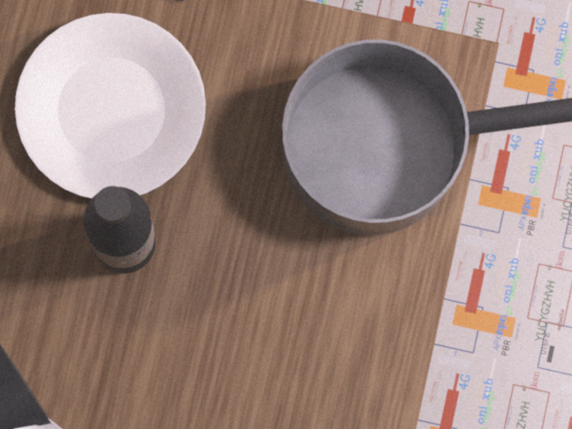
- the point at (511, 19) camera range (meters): 3.27
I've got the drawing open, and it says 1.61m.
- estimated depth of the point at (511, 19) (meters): 1.61
